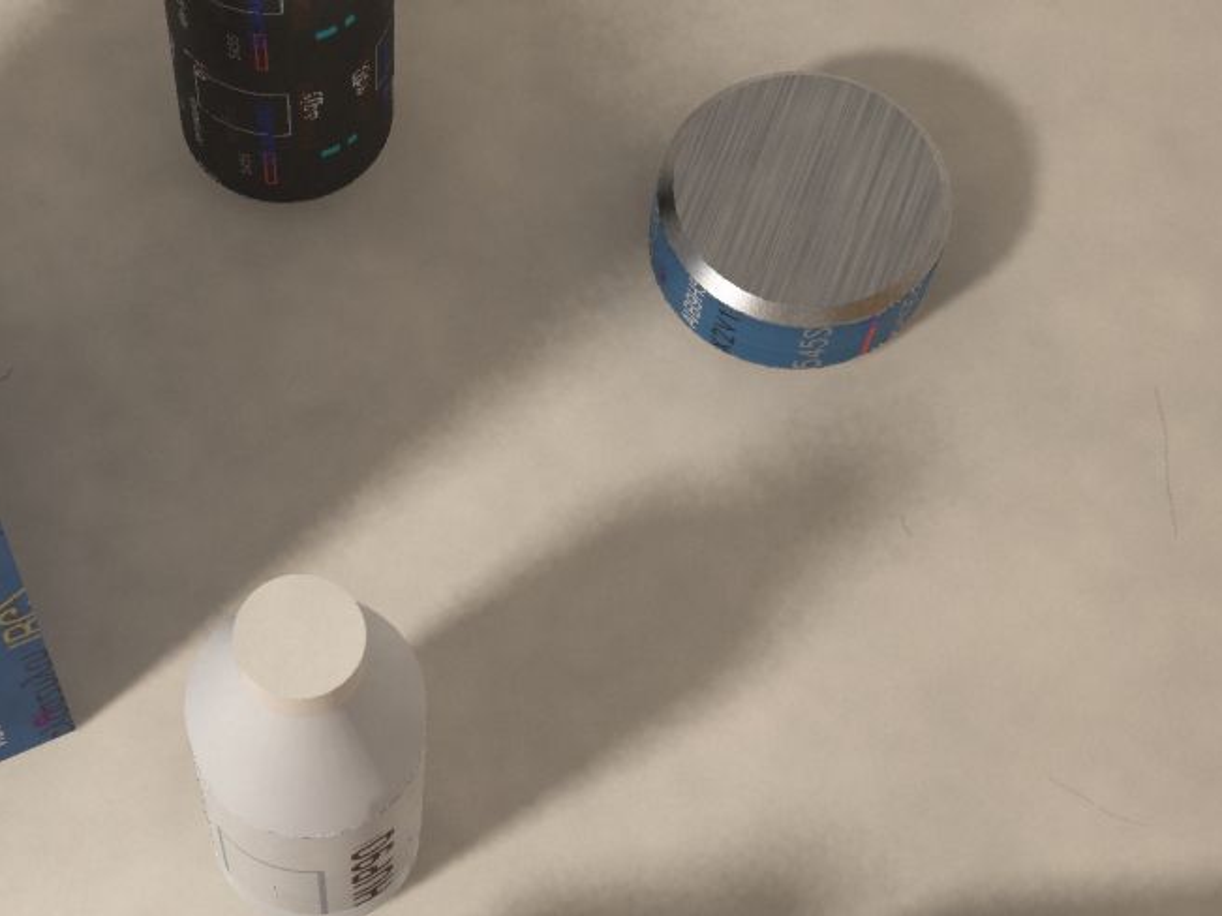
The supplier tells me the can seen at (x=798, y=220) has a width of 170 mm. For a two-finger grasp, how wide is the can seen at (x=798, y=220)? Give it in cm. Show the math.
Real size = 17.0 cm (as stated)
Answer: 17.0 cm
